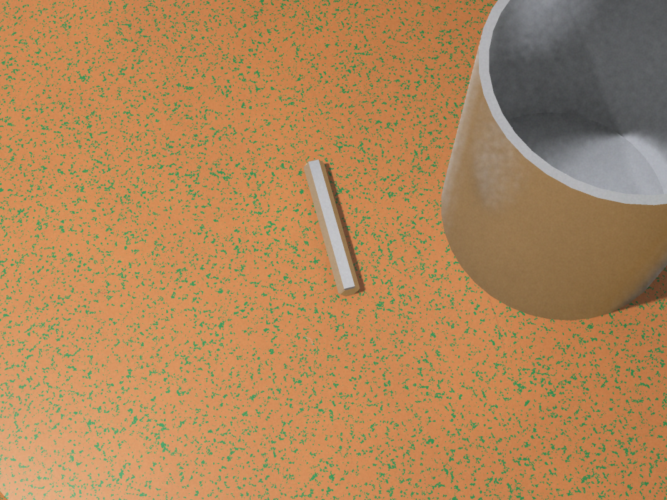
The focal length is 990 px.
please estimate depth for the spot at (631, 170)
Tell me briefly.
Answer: Roughly 14.9 in from the viewpoint.
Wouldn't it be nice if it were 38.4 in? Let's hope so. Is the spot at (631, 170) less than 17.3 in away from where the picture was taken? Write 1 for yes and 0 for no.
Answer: 1
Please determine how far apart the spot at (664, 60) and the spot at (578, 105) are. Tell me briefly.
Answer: Around 1.9 in.
